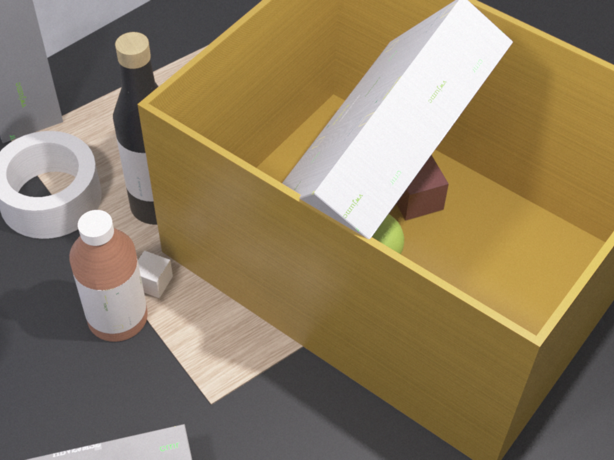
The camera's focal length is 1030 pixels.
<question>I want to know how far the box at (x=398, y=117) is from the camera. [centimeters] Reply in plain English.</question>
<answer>The box at (x=398, y=117) is at a depth of 82.9 centimeters.</answer>
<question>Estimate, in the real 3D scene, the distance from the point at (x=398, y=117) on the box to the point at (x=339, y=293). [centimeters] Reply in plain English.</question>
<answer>From the point at (x=398, y=117) on the box to the point at (x=339, y=293) it is 16.6 centimeters.</answer>
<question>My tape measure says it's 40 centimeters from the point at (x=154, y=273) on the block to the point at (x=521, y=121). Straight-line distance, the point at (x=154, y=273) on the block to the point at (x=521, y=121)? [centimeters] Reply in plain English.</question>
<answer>Straight-line distance, the point at (x=154, y=273) on the block to the point at (x=521, y=121): 40 centimeters.</answer>
